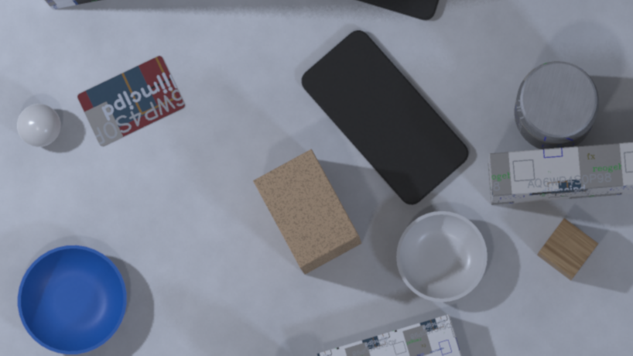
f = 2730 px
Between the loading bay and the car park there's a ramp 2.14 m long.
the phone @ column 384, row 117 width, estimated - 0.08 m
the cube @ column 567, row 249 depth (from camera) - 2.46 m
